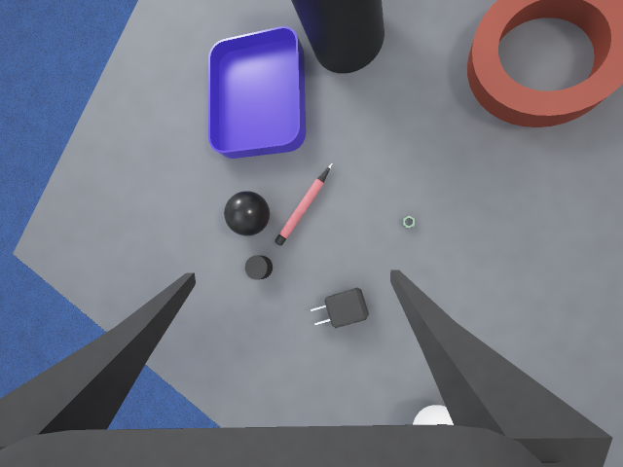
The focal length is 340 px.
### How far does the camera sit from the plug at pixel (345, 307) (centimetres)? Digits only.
29.6

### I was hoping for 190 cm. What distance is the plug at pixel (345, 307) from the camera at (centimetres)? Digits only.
29.6

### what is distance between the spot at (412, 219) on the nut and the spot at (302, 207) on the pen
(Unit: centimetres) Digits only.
10.1

